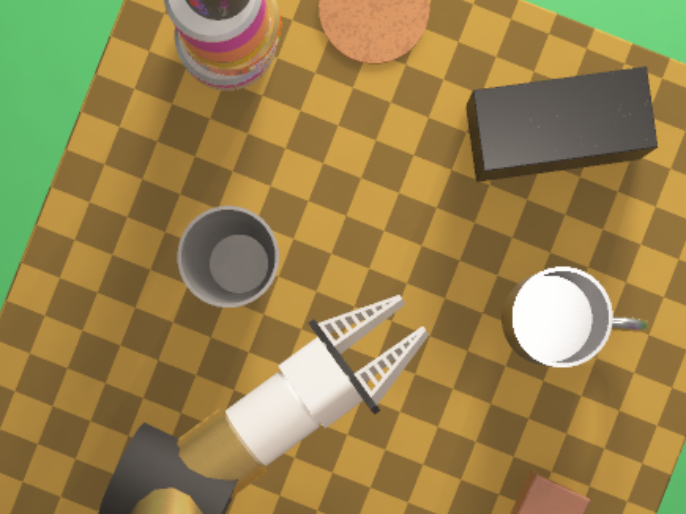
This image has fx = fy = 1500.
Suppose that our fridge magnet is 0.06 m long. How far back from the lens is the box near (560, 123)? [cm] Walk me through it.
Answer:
Physical size ≈ 14.8 cm
Opposite edges: (471, 136), (652, 111)
Apparent size = √((652 - 471)² + (136 - 111)²) = 183 px
Depth = focal length · physical size / apparent size = 1500 · 14.8 / 183 = 121.3 cm
